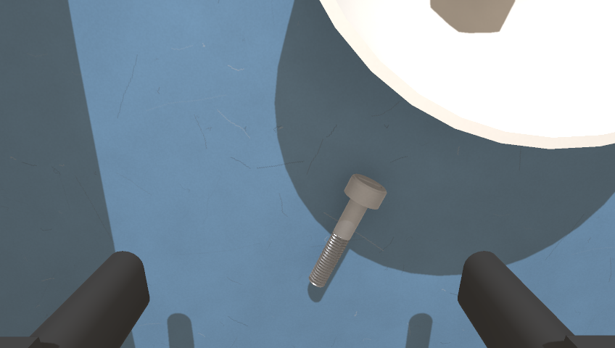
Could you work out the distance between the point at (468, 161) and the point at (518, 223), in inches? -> 1.5 inches
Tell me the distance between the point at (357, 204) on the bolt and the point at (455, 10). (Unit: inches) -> 3 inches
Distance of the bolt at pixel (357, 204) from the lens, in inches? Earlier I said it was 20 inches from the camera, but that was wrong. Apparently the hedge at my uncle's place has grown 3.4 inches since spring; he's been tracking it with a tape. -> 4.9 inches
